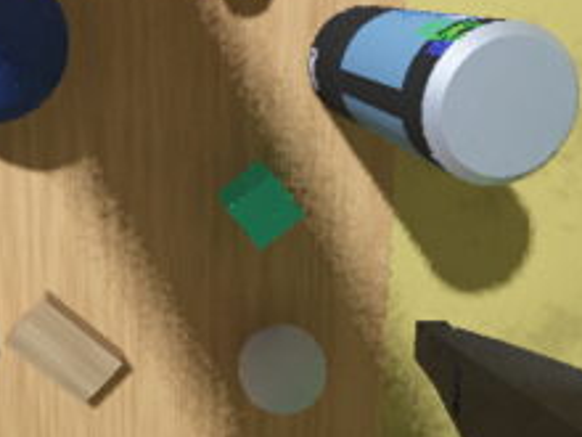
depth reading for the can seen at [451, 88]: 24.4cm
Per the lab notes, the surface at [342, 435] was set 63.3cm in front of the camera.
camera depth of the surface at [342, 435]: 63.3cm
